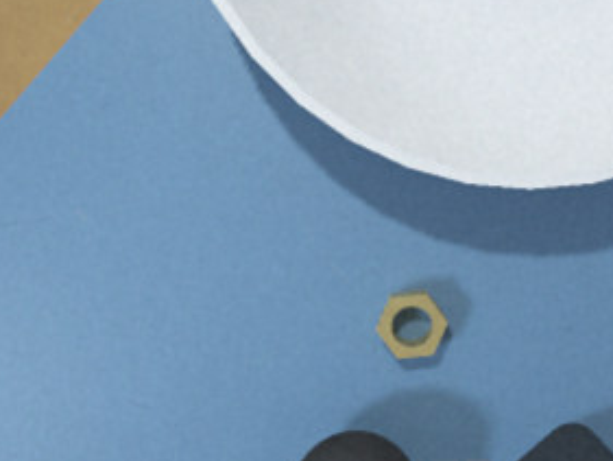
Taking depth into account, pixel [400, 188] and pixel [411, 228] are 0.013 m apart.
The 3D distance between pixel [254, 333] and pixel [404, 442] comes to 0.061 m.
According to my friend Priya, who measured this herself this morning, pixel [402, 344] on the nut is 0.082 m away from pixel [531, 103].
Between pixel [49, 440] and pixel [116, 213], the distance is 0.081 m.
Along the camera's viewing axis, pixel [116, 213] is 0.249 m out.
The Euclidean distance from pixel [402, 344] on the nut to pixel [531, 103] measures 0.082 m.
